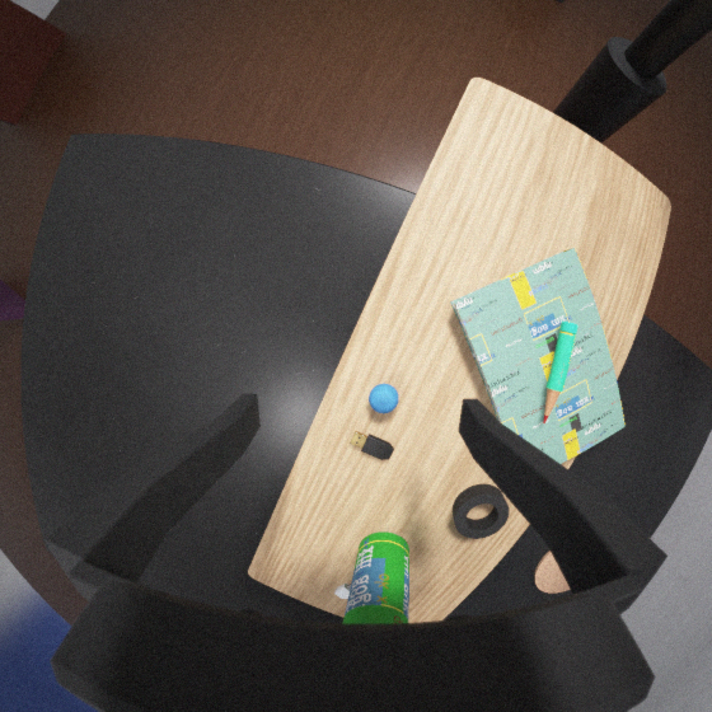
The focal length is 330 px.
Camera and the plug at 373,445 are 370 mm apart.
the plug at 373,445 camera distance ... 370 mm
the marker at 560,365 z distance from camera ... 295 mm
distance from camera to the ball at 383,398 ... 337 mm
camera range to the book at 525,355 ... 315 mm
